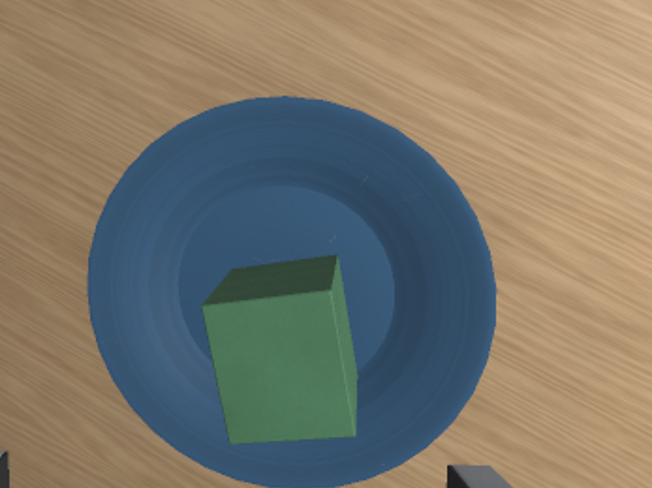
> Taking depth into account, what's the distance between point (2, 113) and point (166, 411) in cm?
About 16.7 centimetres
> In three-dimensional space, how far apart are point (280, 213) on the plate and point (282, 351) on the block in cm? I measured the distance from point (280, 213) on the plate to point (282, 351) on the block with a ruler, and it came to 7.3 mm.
It looks closer to 7.3 centimetres, so I'd double-check that 7.3 mm.
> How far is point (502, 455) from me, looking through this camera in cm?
About 30.2 centimetres
